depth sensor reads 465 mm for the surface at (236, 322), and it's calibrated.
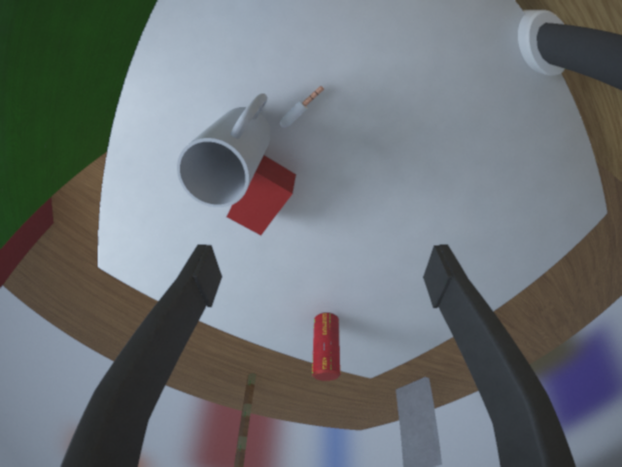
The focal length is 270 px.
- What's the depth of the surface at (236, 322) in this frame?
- 465 mm
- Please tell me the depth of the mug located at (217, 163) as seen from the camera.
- 235 mm
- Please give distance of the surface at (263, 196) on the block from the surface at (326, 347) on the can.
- 249 mm
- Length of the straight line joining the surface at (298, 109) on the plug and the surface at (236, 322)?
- 385 mm
